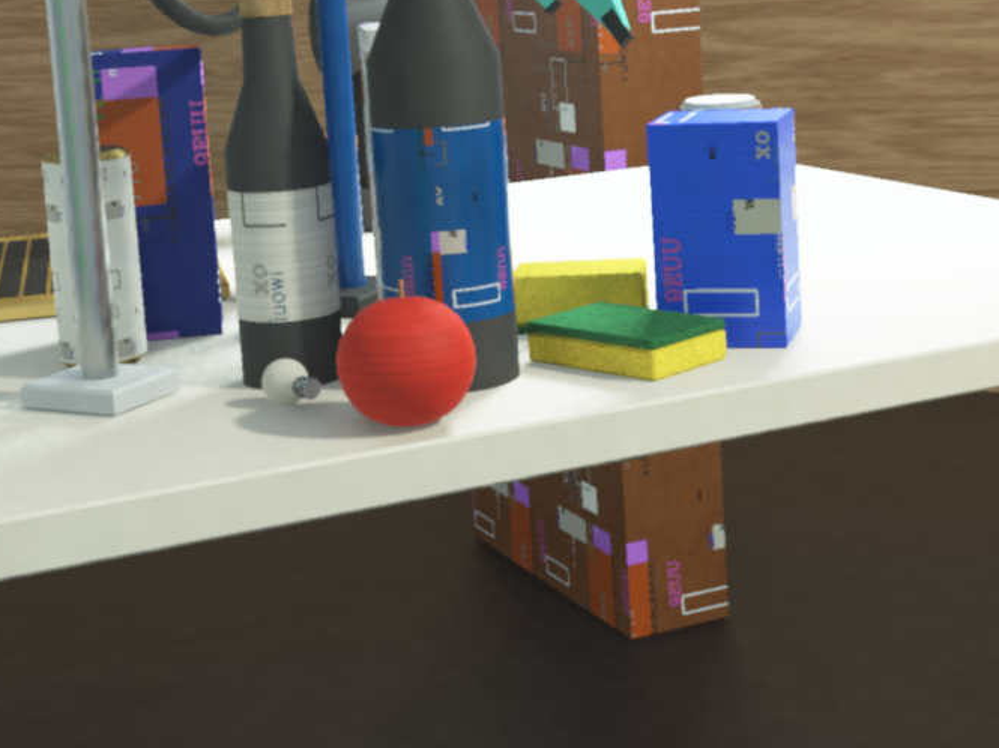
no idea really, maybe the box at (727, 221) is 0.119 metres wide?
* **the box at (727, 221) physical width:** 0.087 metres.
